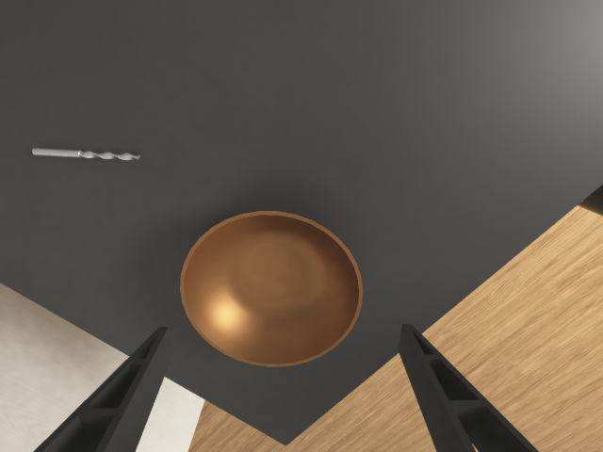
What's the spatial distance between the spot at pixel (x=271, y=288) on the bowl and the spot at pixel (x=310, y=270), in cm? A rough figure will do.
4 centimetres
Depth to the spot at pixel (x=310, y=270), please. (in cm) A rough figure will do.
30 centimetres
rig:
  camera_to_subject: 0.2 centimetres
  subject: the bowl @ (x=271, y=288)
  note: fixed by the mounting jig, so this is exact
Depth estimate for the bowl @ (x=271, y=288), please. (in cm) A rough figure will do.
I think there's been a mix-up: it looks like 30 centimetres, not 0.2 centimetres.
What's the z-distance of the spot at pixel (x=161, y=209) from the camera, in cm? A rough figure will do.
28 centimetres
